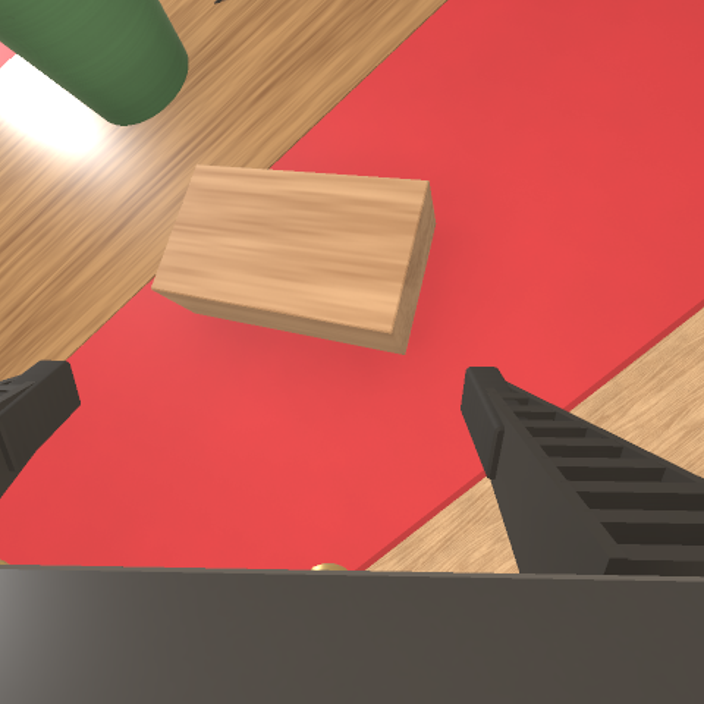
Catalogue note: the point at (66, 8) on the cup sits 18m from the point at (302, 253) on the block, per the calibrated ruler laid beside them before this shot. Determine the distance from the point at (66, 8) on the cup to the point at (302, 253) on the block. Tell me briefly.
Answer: That 18m doesn't fit this picture. I'd estimate 0.137m.
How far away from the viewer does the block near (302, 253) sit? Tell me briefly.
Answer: Estimated at 0.151m.
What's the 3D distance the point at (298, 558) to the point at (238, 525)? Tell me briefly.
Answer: Around 0.025m, point to point.
